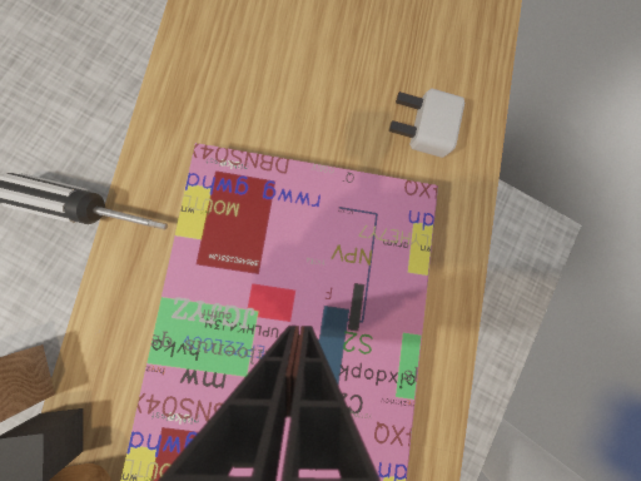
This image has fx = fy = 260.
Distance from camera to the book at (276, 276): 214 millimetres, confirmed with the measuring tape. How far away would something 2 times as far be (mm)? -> 428 millimetres
